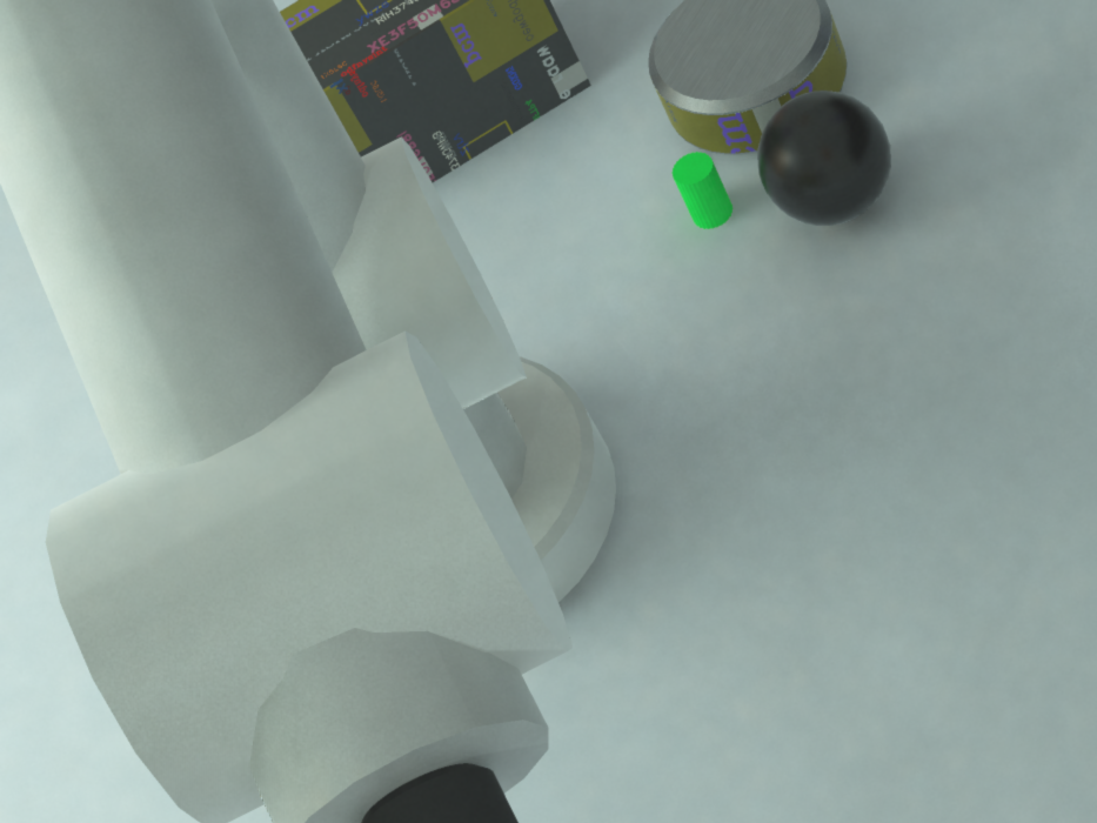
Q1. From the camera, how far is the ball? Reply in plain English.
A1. Estimated at 103.3 centimeters.

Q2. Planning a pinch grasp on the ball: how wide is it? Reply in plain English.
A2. It measures about 5.5 centimeters.

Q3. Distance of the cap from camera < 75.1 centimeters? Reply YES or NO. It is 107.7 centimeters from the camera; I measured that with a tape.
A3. NO

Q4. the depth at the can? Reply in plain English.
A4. 109.7 centimeters from the camera.

